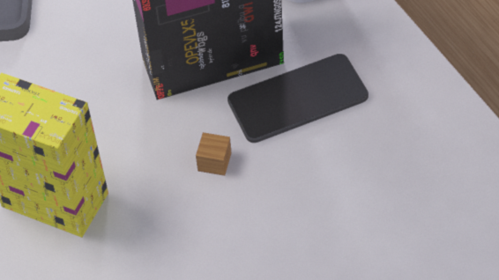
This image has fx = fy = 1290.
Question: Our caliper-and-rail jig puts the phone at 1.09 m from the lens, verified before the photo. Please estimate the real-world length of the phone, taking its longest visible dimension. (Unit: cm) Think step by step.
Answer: Distance = 109.0 cm (as stated)
Edge pixels: (236, 120), (358, 74)
Apparent size = √((358 − 236)² + (120 − 74)²) = 130 px
Actual size = distance × apparent size ÷ focal length = 109.0 × 130 ÷ 1290 = 11.0 cm
